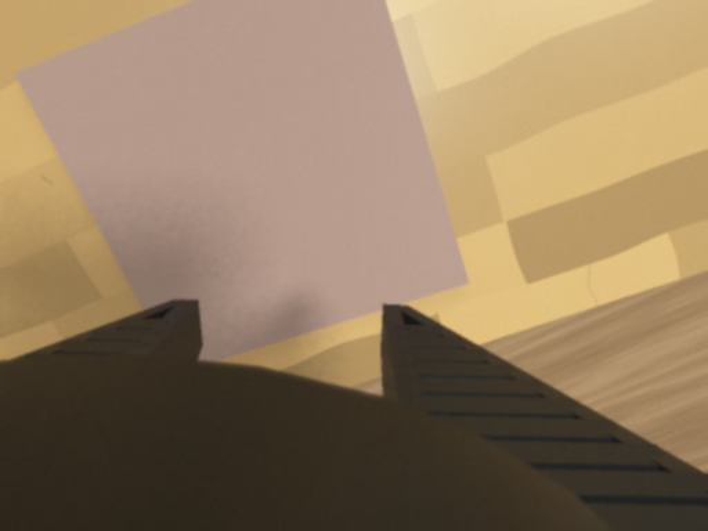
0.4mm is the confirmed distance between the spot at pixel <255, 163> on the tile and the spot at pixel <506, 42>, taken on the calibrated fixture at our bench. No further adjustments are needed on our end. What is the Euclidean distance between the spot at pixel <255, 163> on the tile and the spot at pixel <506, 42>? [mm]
About 79mm, going by the photo. Is 0.4mm a typo?
